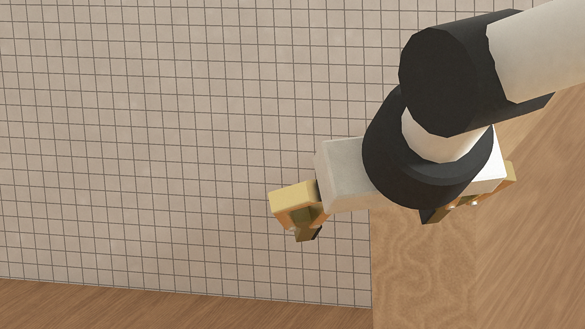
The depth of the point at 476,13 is 264.1 centimeters.
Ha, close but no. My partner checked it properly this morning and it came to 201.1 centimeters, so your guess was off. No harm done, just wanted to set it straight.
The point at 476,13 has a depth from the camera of 201.1 centimeters.
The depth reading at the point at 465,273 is 119.4 centimeters.
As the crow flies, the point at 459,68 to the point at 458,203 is 17.5 centimeters.
